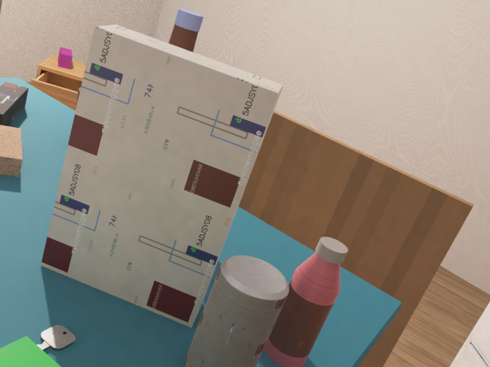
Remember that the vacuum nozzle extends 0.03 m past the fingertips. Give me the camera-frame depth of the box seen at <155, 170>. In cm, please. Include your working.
Physical size ≈ 18.4 cm
Edge pixels: (68, 143), (238, 206)
Apparent size = sqrt((238 - 68)^2 + (206 - 143)^2) = 181 px
Focal length ≈ 540 px
Distance from the camera = focal length * physical size / apparent size = 540 * 18.4 / 181 = 54.9 cm
